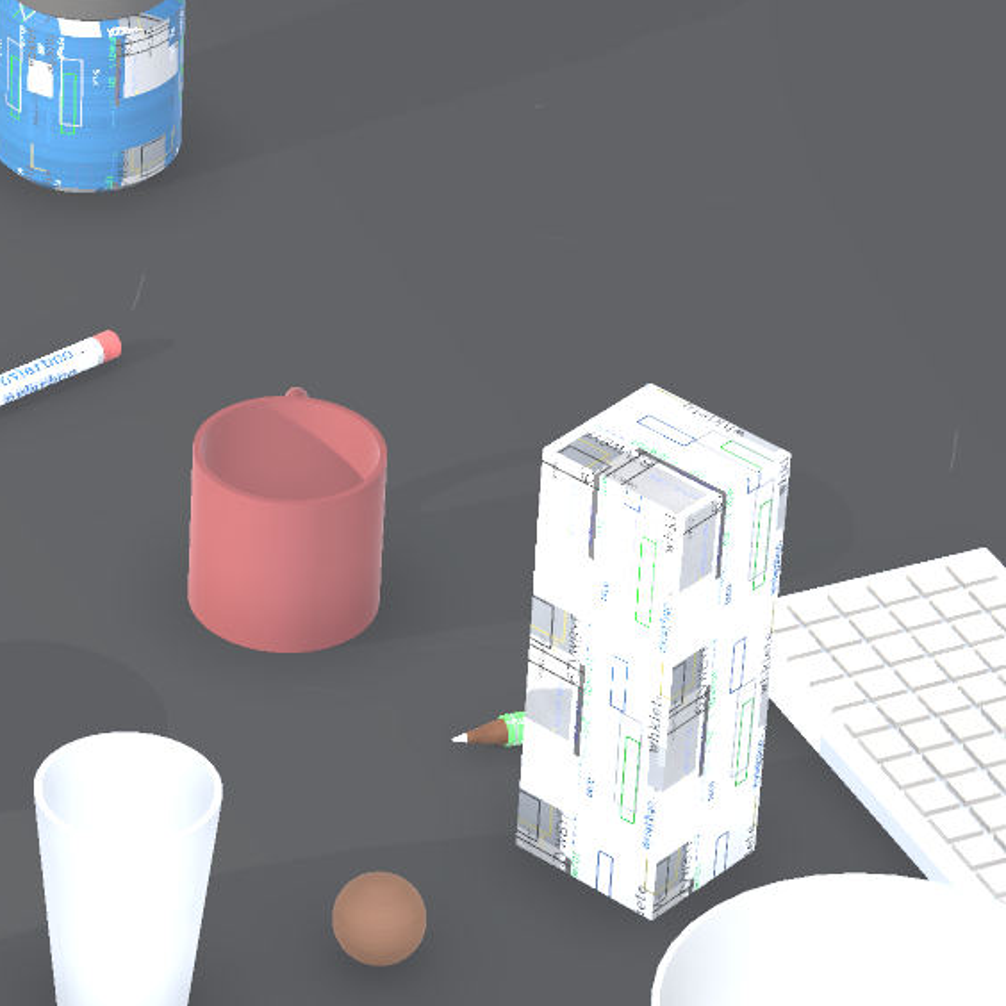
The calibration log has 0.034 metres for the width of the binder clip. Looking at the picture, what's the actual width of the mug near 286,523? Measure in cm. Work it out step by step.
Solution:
Distance from the camera ≈ 276.4 cm
Edge pixels: (192, 515), (382, 524)
Span in the image = √((382 - 192)² + (524 - 515)²) = 190 px
Focal length ≈ 6640 px
Physical span = distance from the camera · span in the image / focal length = 276.4 · 190 / 6640 = 7.9 cm
